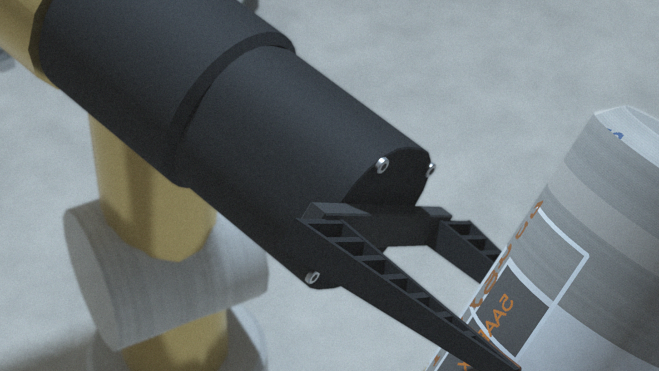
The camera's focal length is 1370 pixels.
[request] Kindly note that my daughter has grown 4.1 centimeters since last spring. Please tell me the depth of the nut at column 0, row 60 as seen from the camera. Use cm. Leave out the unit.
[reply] 107.5
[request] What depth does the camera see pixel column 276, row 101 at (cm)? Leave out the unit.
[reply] 40.3
